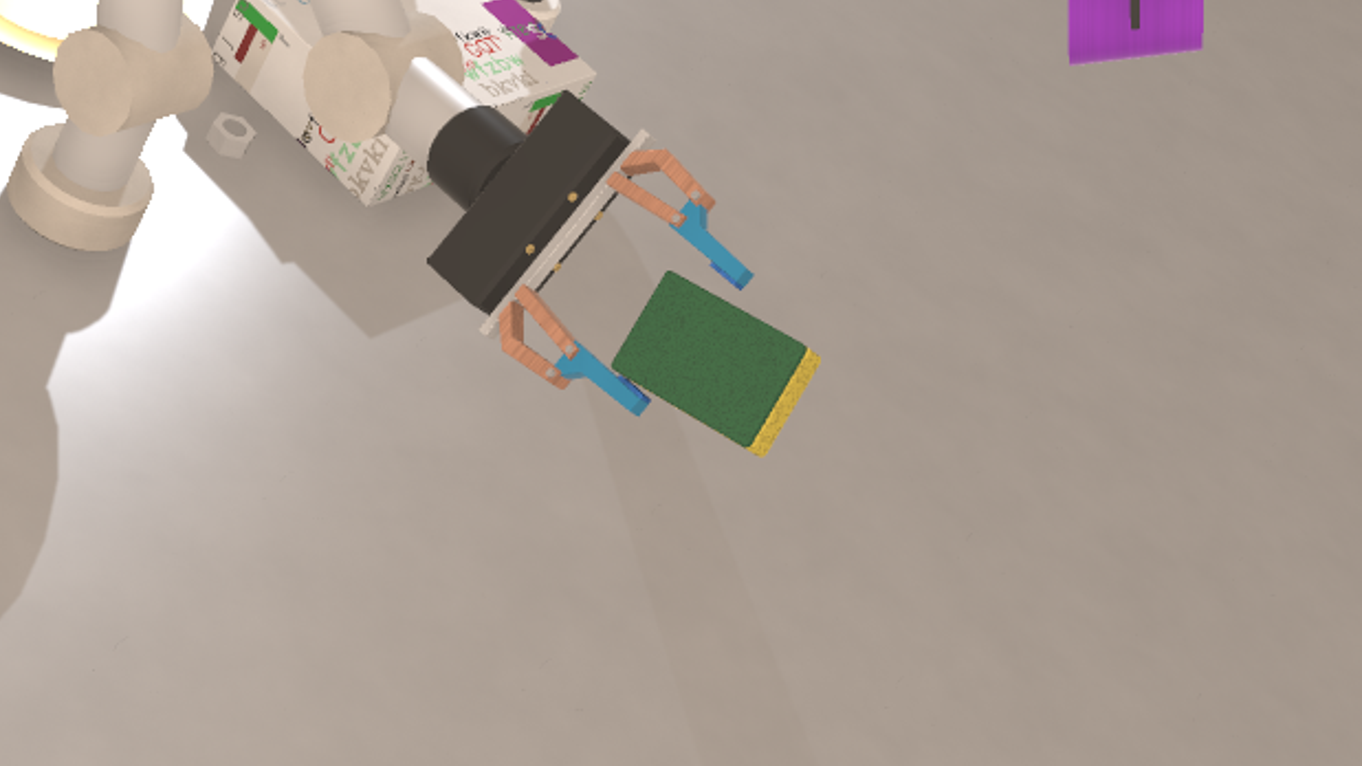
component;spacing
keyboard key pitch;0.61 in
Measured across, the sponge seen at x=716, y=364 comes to 2.2 in.
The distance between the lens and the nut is 61.3 in.
